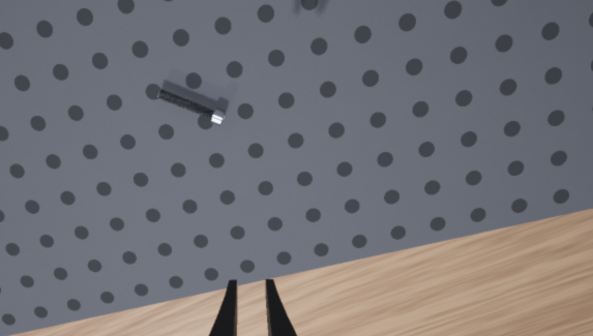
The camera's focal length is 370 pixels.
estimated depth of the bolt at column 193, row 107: 203mm.
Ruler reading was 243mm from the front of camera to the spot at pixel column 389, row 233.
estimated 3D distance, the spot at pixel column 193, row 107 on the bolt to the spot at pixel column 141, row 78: 35mm.
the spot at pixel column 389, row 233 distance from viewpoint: 243mm.
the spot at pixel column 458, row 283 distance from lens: 258mm.
